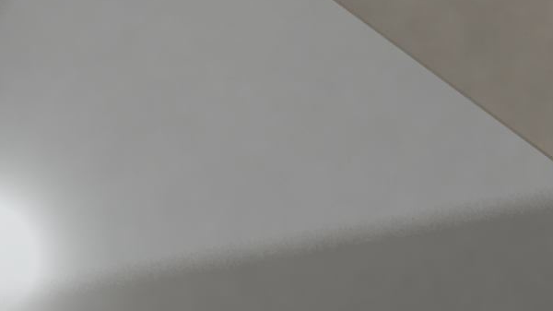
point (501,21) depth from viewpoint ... 2.6 m.
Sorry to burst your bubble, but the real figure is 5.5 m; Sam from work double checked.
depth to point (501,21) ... 5.5 m.
